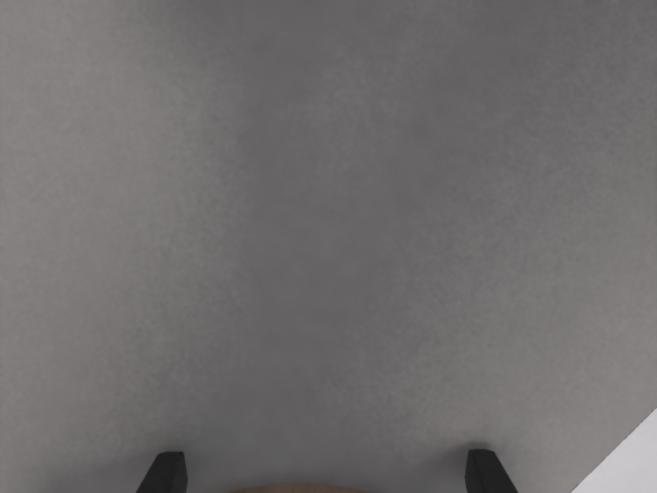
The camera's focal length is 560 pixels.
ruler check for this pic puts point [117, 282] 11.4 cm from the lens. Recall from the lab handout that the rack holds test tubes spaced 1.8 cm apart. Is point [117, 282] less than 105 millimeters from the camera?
no
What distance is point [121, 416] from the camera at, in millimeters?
129
